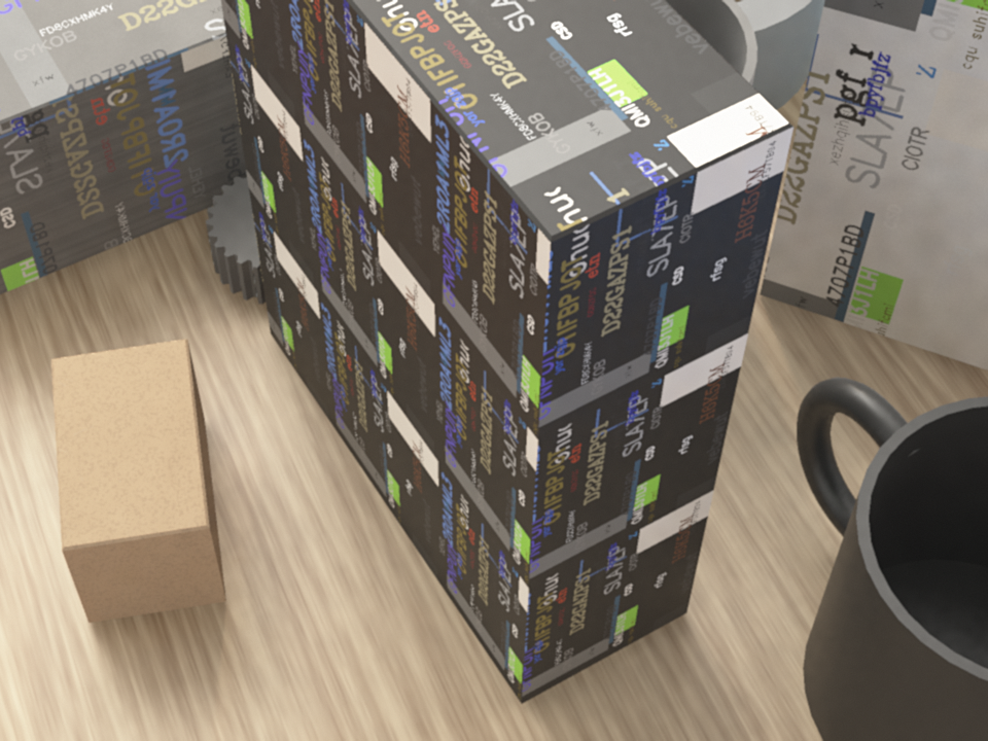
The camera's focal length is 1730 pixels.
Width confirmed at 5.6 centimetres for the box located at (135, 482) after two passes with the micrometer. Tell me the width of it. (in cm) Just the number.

5.6

